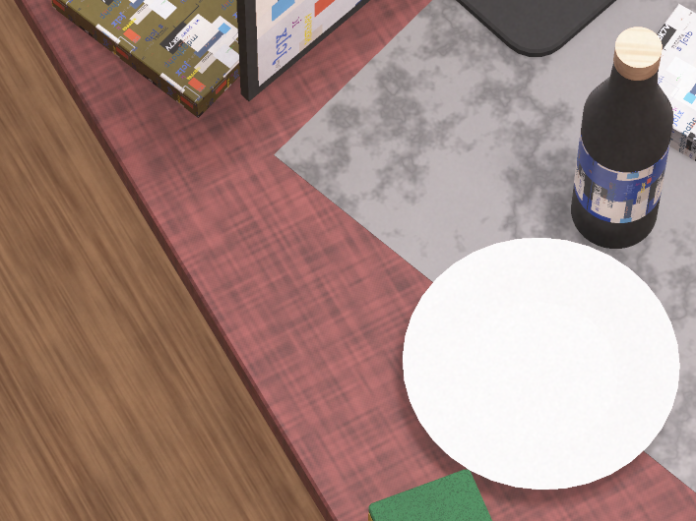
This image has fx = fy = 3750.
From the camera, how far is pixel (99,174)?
The camera is 3.37 m from pixel (99,174).
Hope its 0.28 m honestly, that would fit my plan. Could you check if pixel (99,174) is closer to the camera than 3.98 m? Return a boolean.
True
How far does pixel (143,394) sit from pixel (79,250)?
Estimated: 0.15 m.
